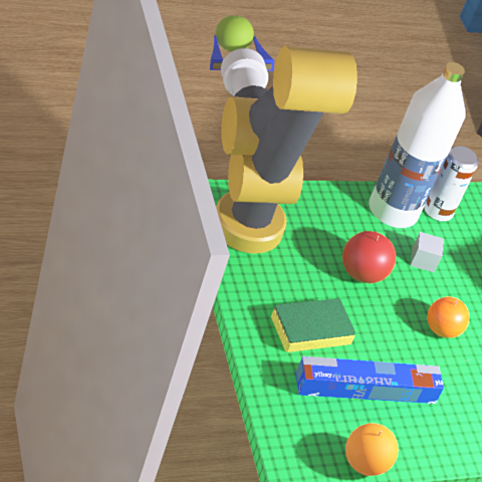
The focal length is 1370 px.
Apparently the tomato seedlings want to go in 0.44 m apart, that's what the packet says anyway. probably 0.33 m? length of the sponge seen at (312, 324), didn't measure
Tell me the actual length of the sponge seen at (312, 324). I'd put the sponge seen at (312, 324) at 0.11 m.
